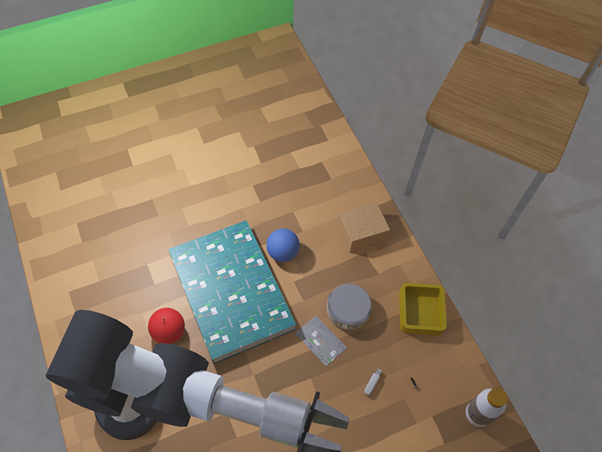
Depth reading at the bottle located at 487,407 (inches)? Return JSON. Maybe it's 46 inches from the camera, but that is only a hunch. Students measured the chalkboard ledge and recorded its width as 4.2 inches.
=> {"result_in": 42.1}
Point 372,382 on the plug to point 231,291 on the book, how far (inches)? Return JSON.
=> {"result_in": 12.3}
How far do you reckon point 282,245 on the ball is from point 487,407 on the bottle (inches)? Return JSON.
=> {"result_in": 18.2}
